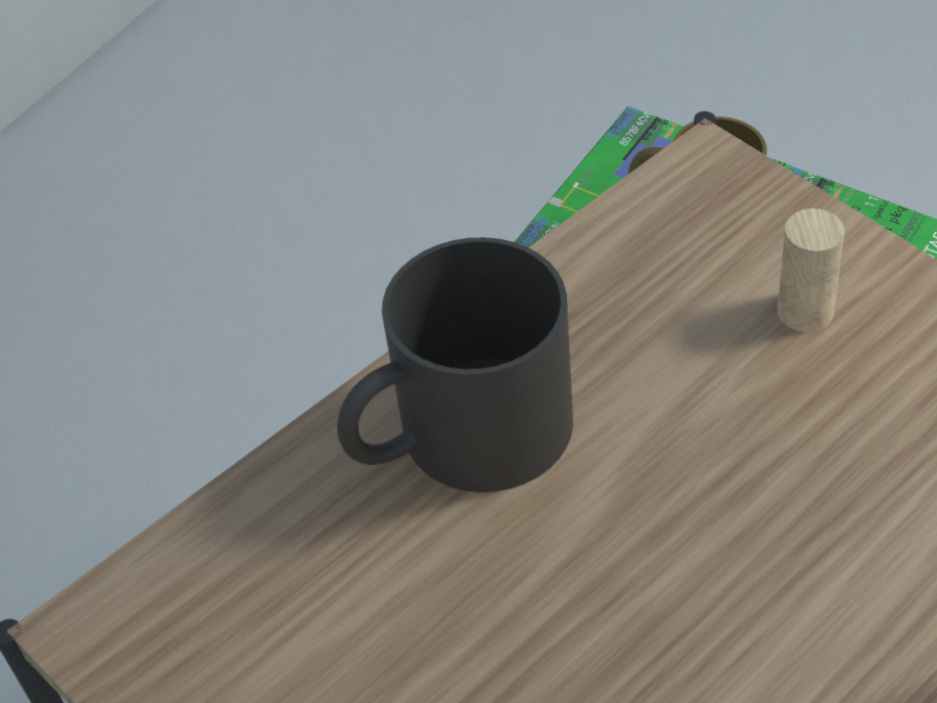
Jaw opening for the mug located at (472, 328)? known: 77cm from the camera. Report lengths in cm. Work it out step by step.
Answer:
Distance from the camera = 77.0 cm (as stated)
Edge pixels: (386, 338), (570, 388)
Apparent size = √((570 − 386)² + (388 − 338)²) = 191 px
Focal length ≈ 1630 px
Actual size = distance from the camera × apparent size ÷ focal length = 77.0 × 191 ÷ 1630 = 9.0 cm
